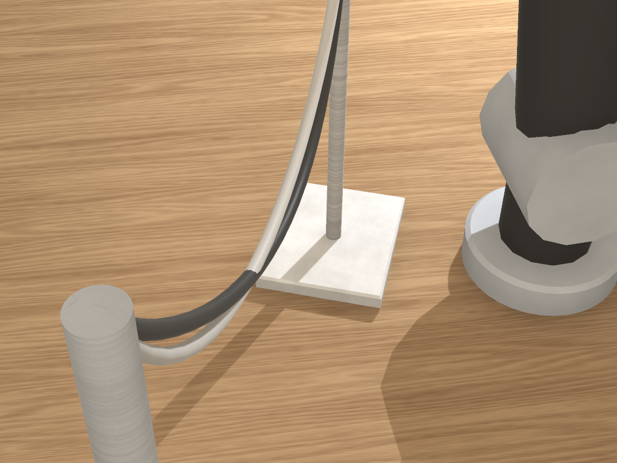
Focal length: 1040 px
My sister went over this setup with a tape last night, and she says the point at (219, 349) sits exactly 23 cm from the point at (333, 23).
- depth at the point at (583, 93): 60 cm
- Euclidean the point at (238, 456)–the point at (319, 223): 20 cm
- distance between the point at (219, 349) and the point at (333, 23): 23 cm
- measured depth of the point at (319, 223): 75 cm
